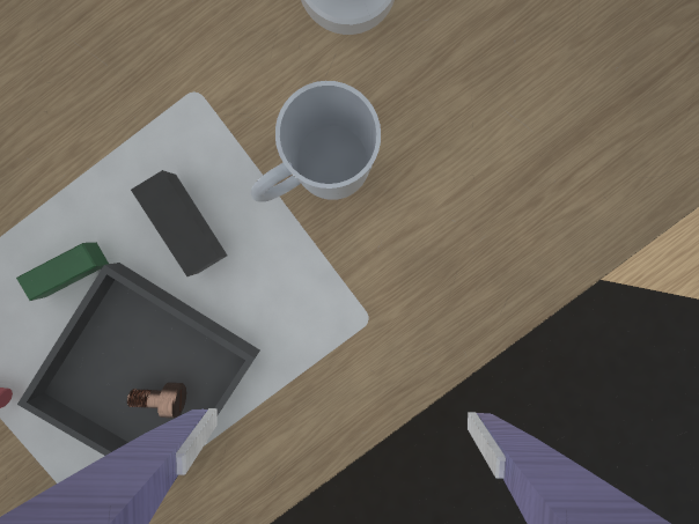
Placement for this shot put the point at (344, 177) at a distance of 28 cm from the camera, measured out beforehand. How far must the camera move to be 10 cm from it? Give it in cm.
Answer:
18 cm
